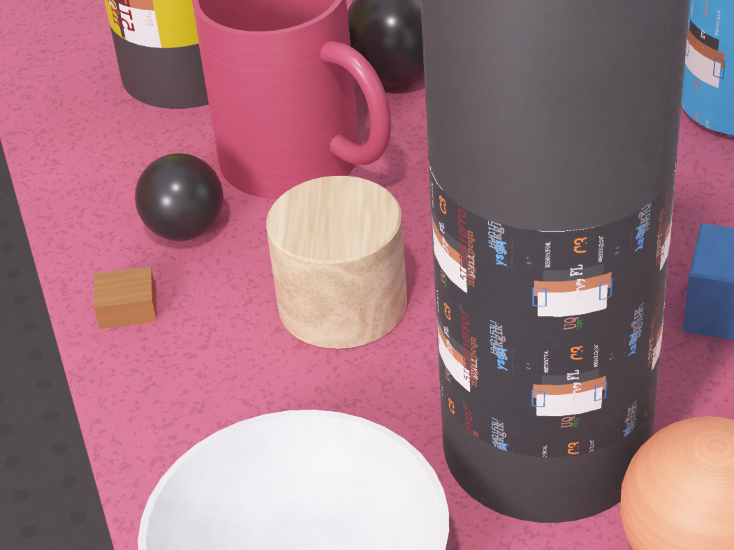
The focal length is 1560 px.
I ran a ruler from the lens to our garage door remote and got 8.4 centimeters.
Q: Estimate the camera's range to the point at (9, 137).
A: 84.5 centimeters
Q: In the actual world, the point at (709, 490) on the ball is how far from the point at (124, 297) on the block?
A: 29.6 centimeters
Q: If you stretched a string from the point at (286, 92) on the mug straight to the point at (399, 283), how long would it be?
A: 11.3 centimeters
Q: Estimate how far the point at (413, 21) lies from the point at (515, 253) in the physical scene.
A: 31.2 centimeters
